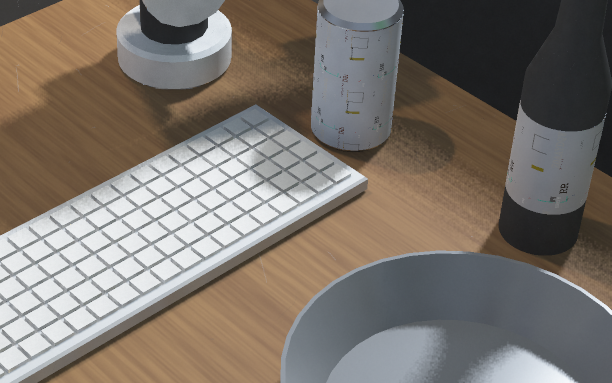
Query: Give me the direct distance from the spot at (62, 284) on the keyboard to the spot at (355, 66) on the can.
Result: 28.3 cm
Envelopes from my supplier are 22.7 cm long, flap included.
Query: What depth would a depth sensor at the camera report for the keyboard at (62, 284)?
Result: 98.5 cm
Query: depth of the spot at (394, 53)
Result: 109.9 cm
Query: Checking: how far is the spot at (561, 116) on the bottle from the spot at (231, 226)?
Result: 25.1 cm
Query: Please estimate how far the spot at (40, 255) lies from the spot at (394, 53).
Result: 31.4 cm
